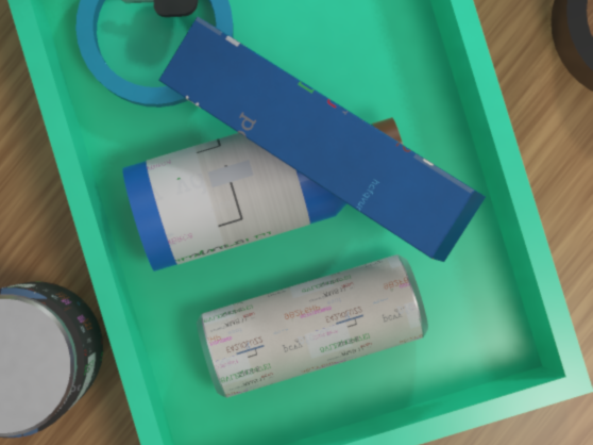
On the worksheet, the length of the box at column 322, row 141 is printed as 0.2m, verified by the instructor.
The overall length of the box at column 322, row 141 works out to 0.2m.
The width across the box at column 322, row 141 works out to 0.04m.
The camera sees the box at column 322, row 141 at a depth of 0.86m.
